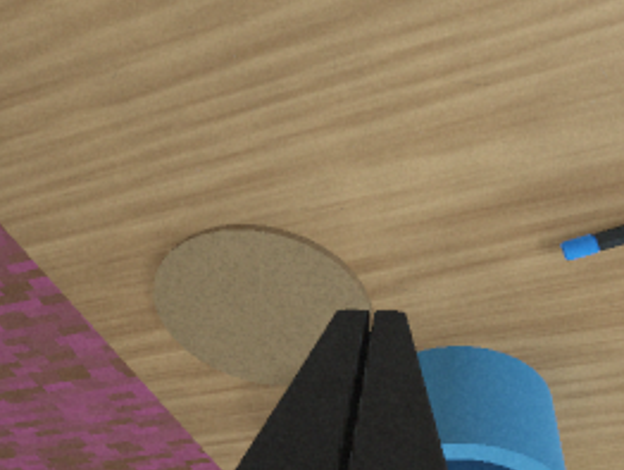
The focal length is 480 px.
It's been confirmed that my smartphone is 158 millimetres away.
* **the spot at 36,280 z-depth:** 1329 millimetres
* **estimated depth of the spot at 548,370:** 238 millimetres
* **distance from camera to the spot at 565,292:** 204 millimetres
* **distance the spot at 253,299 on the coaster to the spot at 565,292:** 144 millimetres
